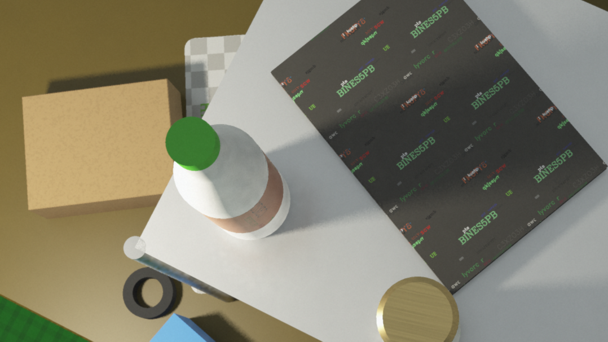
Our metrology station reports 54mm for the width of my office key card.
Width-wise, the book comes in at 149mm.
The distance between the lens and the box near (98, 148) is 1418mm.
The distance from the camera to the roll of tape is 1436mm.
